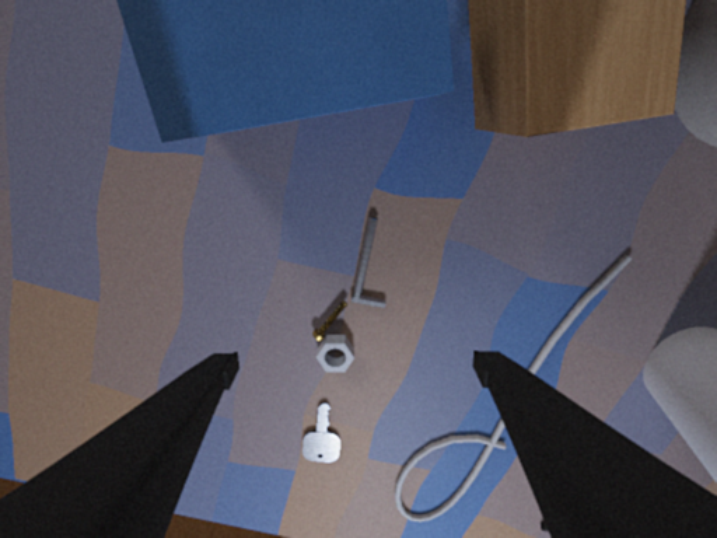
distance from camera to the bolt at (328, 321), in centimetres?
About 24 centimeters from the camera.
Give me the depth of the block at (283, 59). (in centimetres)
Roughly 14.3 centimeters from the viewpoint.
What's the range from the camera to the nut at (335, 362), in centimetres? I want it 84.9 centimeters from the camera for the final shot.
That's 25.1 centimeters.
